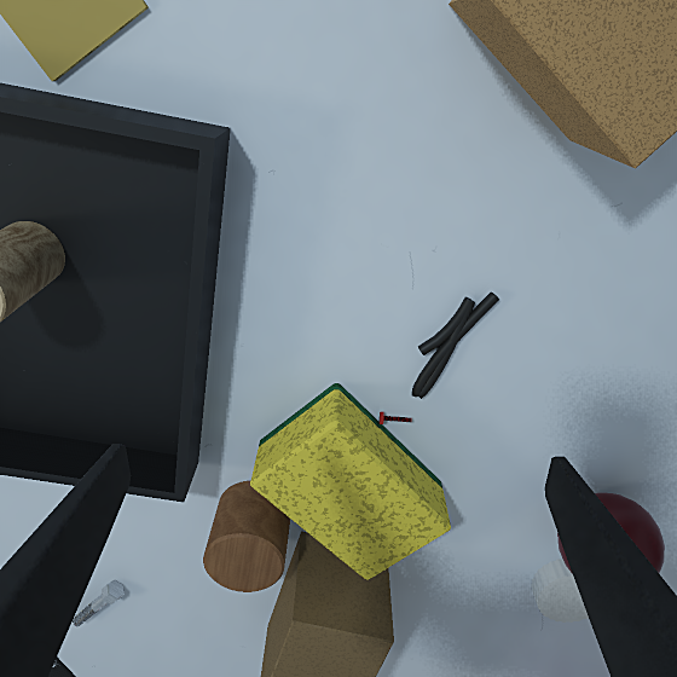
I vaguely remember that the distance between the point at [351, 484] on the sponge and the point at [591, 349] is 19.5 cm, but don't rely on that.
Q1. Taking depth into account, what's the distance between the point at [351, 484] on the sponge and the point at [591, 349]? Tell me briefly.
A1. Close to 14.9 cm.

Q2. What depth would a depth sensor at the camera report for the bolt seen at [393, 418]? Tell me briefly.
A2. The bolt seen at [393, 418] sits about 33.1 cm away.

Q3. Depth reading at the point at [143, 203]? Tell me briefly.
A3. It's 27.9 cm away.

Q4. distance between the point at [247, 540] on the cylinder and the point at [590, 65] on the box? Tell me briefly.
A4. I'd say 27.3 cm.

